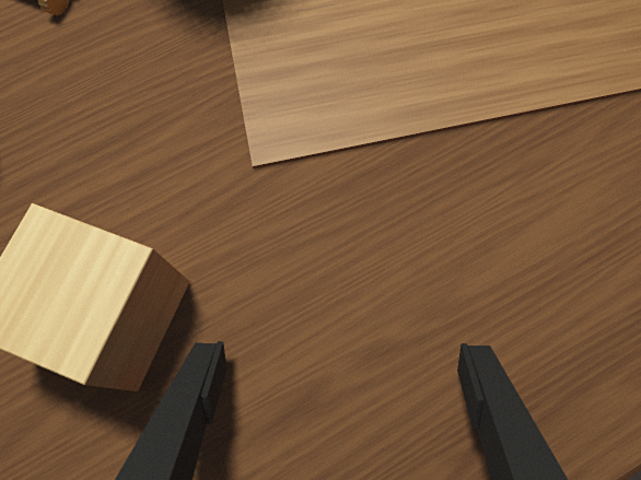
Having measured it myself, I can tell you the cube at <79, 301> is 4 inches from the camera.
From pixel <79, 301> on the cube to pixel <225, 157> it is 2 inches.
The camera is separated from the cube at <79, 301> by 4 inches.
